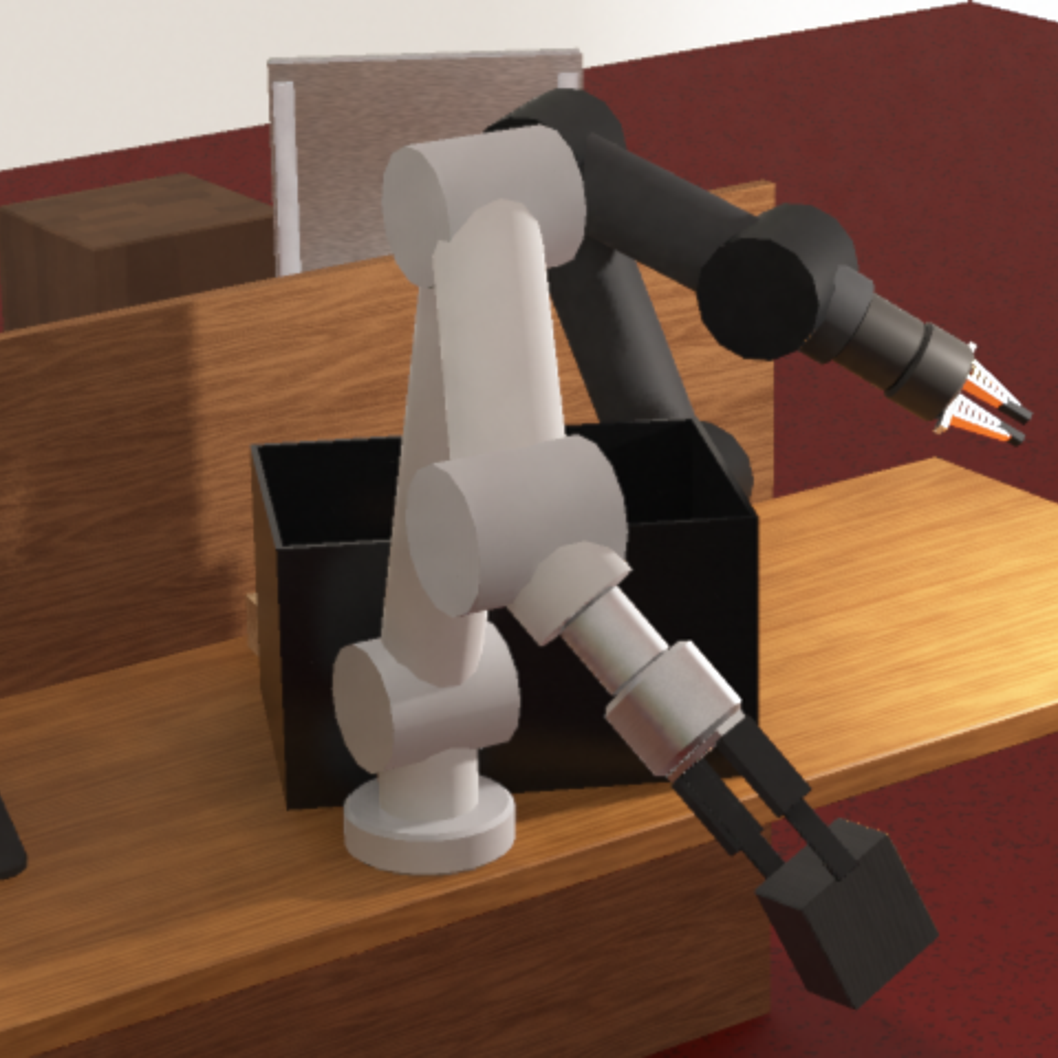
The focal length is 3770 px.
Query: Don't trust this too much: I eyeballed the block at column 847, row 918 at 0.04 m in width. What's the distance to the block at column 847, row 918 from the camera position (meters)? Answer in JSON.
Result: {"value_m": 2.38}
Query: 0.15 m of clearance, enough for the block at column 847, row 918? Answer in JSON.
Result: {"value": true}
